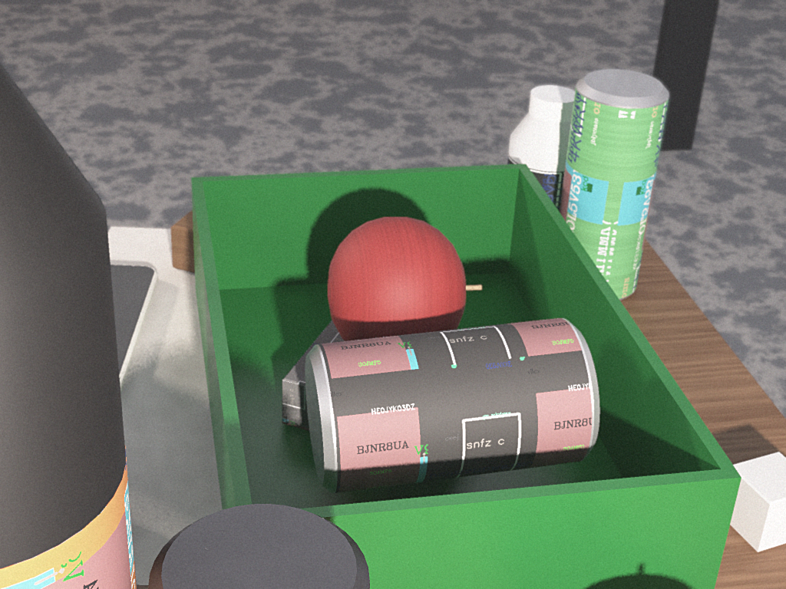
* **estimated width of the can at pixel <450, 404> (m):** 0.06
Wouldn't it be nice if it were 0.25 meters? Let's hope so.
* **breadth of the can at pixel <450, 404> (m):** 0.06
